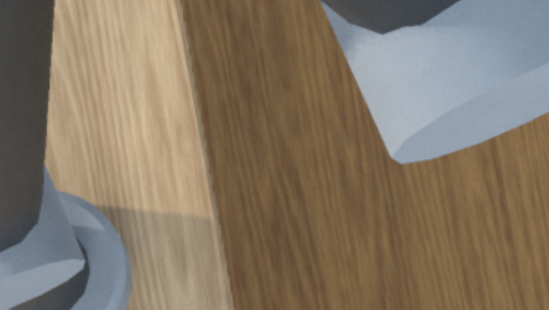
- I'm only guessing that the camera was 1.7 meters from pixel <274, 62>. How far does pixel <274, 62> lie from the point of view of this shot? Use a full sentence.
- The camera sees pixel <274, 62> at a depth of 1.608 meters.
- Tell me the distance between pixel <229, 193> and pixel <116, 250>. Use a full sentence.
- Pixel <229, 193> and pixel <116, 250> are 0.743 meters apart.
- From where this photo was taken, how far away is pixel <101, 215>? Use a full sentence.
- The depth of pixel <101, 215> is 0.847 meters.
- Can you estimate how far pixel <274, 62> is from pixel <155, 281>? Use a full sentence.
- A straight line from pixel <155, 281> to pixel <274, 62> would be 0.751 meters long.
